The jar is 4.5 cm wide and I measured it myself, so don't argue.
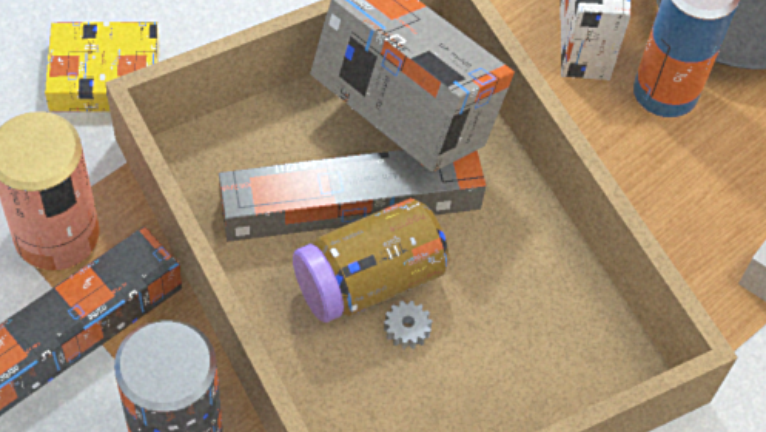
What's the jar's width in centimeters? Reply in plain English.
The jar measures 4.5 centimetres across.

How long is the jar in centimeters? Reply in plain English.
The true length of the jar, not its pixel size, is 8.4 centimetres.

